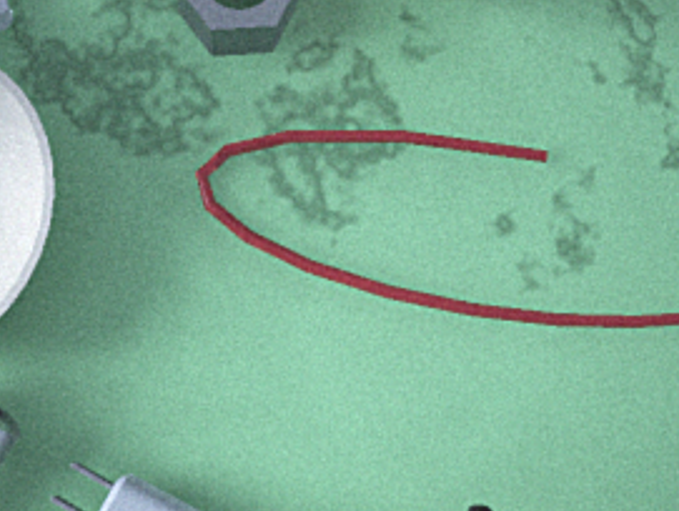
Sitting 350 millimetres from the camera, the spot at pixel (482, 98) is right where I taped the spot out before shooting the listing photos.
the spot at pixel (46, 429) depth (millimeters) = 290
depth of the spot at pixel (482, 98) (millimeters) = 350
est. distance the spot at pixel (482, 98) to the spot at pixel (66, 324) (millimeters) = 213
